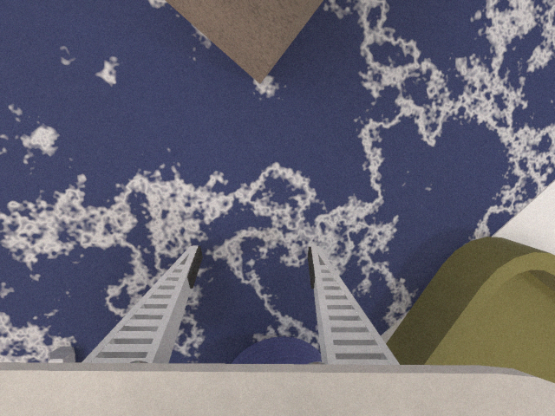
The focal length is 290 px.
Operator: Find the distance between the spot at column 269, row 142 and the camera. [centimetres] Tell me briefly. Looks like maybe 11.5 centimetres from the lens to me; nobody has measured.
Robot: About 11.9 centimetres.
